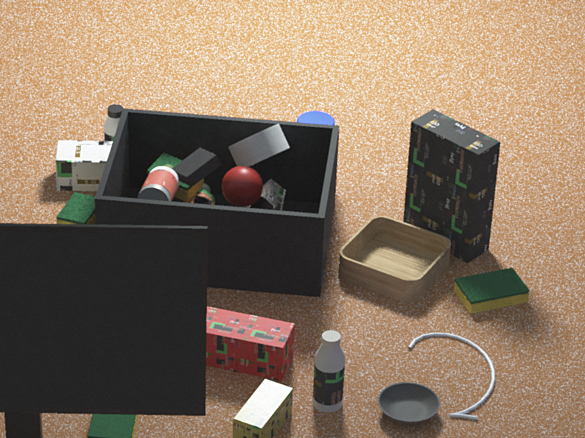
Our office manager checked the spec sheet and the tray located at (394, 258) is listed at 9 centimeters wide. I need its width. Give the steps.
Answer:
Real size = 9.0 cm, as given
Answer: 9.0 cm
